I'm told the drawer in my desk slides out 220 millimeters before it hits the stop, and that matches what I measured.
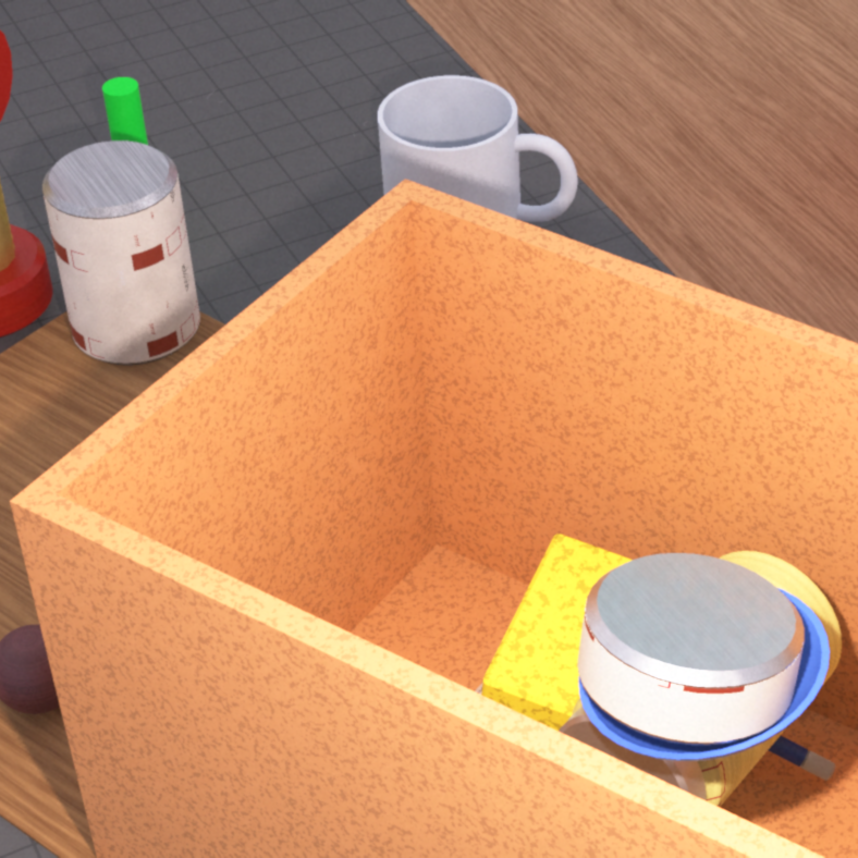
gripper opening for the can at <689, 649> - 82 millimeters.
